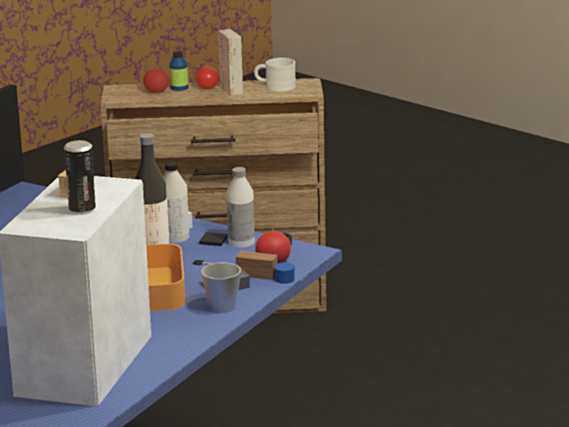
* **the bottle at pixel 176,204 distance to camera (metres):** 4
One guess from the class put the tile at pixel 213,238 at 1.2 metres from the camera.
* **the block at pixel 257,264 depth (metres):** 3.83
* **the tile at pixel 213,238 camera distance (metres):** 4.03
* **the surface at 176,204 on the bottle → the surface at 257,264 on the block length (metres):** 0.29
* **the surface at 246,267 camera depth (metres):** 3.84
